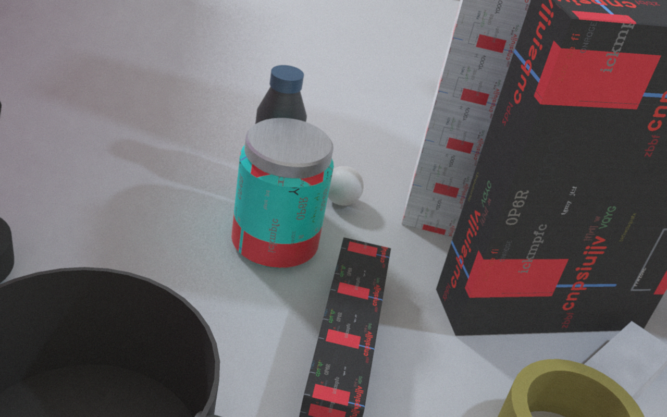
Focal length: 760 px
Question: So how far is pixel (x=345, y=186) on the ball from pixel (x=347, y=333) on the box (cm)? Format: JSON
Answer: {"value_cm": 20.5}

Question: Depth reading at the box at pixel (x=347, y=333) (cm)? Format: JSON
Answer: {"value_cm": 57.9}

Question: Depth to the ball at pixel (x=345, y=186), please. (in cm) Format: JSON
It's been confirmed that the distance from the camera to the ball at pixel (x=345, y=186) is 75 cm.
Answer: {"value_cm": 75}

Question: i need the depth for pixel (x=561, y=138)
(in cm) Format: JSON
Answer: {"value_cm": 53.9}

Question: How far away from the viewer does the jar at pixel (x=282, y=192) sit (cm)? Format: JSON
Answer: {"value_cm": 62.7}

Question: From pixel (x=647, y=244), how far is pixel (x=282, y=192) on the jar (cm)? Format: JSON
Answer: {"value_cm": 30.3}

